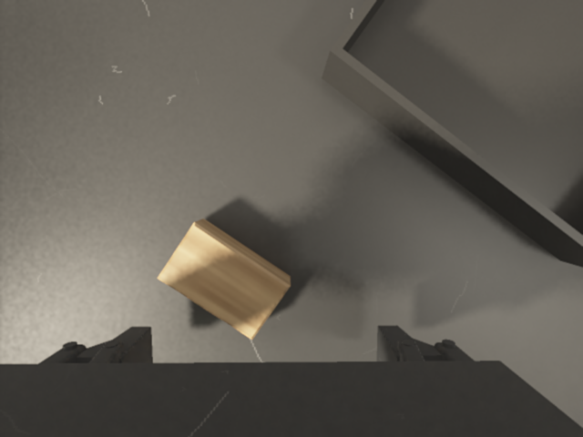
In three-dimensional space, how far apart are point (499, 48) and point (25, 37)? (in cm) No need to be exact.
21

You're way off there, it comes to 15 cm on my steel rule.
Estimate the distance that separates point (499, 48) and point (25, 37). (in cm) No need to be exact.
15

